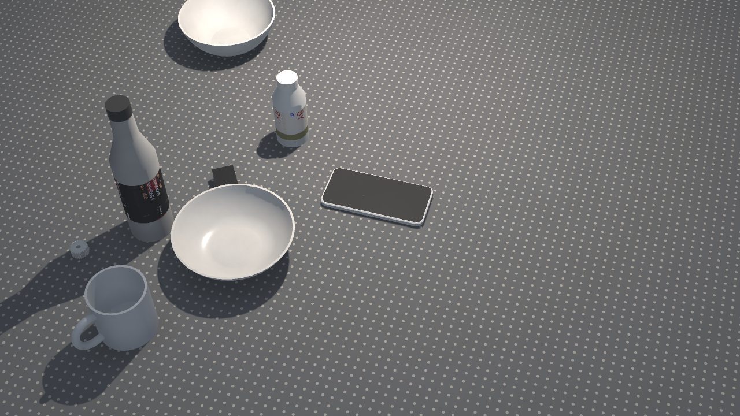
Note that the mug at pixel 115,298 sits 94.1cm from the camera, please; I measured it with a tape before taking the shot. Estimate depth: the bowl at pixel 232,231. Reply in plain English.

Depth: 101.1cm.

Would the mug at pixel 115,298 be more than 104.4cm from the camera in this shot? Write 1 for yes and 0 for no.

0

